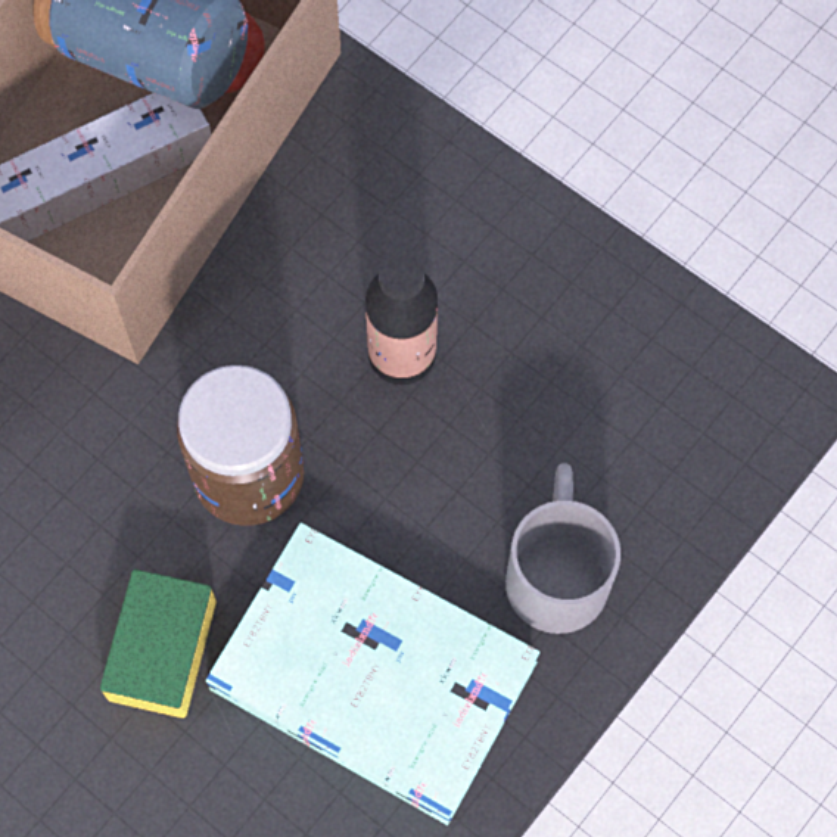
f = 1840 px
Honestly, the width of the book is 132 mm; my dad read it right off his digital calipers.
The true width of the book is 132 mm.
